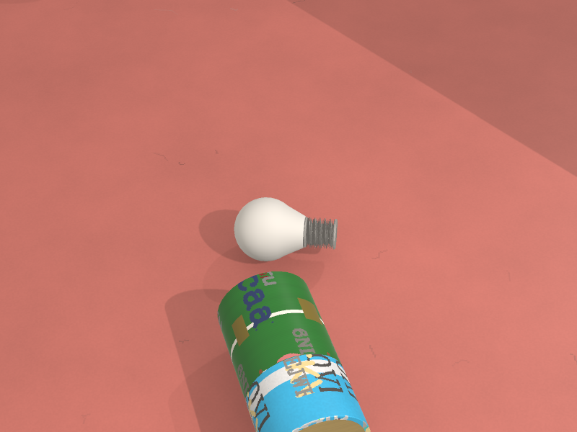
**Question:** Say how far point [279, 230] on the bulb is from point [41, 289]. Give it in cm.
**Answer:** 9.2

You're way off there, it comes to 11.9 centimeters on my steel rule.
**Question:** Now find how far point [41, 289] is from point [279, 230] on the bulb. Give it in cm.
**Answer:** 11.9

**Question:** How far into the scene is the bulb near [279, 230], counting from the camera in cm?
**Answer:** 47.1

